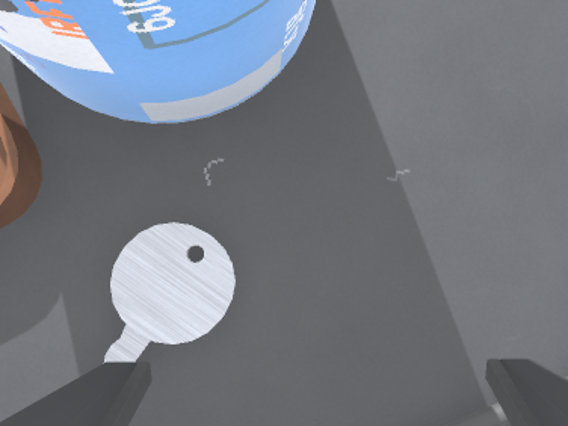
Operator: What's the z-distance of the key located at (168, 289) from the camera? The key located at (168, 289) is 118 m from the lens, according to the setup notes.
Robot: I think there's been a mix-up: it looks like 118 mm, not 118 m.
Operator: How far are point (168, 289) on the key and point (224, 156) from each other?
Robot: 34 mm.
